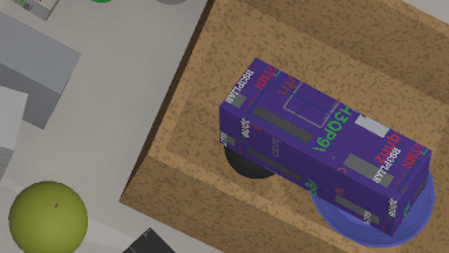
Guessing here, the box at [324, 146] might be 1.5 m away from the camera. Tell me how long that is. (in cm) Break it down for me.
Distance ≈ 187.5 cm
Endpoints: (226, 95), (418, 197)
Span in the image = √((418 - 226)² + (197 - 95)²) = 217 px
Focal length ≈ 1880 px
True span = distance × span in the image / focal length = 187.5 × 217 / 1880 = 21.6 cm
